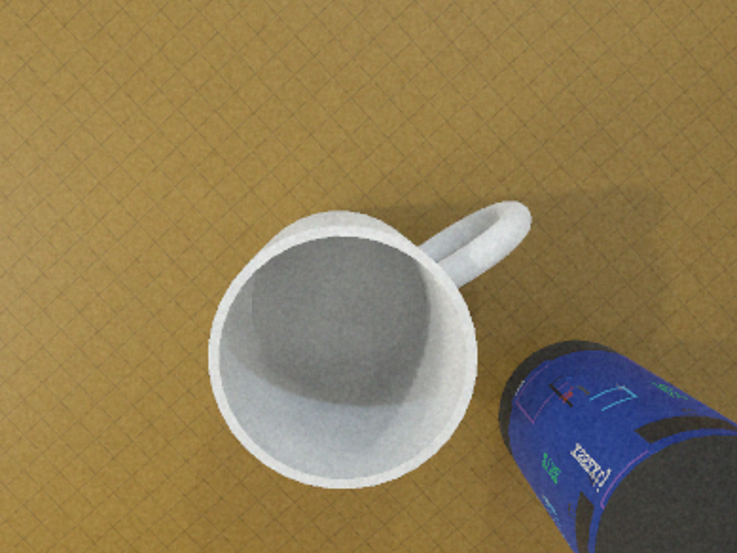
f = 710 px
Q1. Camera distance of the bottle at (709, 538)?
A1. Maybe 16.9 centimetres.

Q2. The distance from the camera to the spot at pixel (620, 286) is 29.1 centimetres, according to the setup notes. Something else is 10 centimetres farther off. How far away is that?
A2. It works out to 39.1 centimetres.

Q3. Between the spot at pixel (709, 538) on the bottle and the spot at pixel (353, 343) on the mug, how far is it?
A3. I get 15 centimetres.

